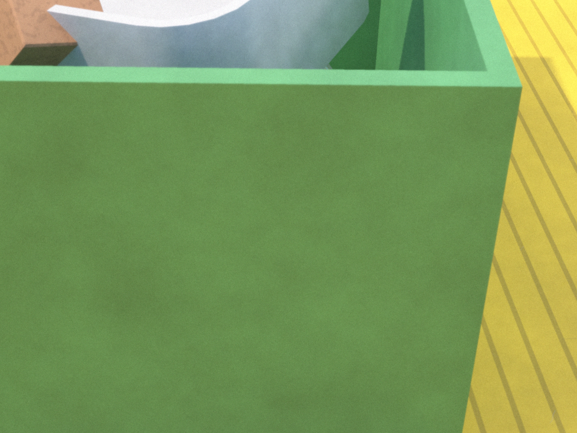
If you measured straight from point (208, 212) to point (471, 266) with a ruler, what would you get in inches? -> Going straight from point (208, 212) to point (471, 266) covers 3.7 inches.
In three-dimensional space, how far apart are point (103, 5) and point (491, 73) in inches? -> The direct distance between point (103, 5) and point (491, 73) works out to 8.8 inches.
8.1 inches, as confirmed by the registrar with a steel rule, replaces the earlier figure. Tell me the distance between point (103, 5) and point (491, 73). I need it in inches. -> The straight-line distance between point (103, 5) and point (491, 73) is 8.1 inches.
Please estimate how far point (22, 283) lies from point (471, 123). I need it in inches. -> The segment joining point (22, 283) and point (471, 123) has a length of 6 inches.
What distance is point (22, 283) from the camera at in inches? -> The distance between the lens and point (22, 283) is 14.6 inches.
